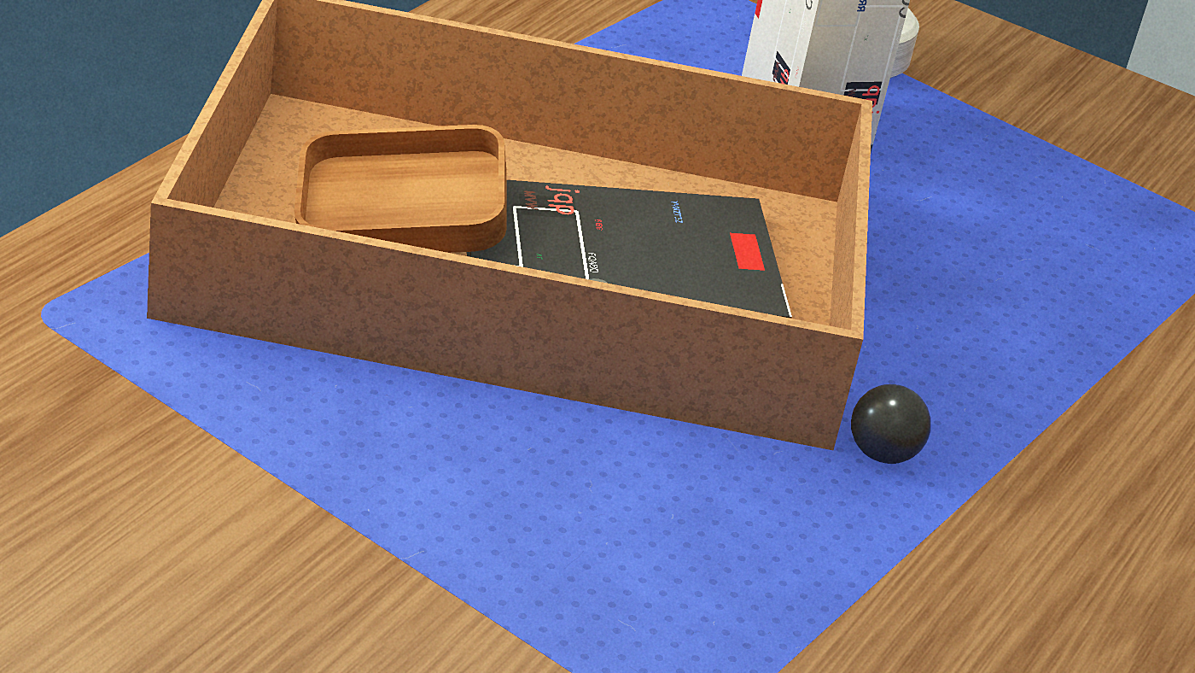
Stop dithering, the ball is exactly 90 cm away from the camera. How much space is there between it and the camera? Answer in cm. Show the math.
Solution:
Depth = 90.0 cm (from the question)
There's nothing to calculate: the depth is 90.0 cm.
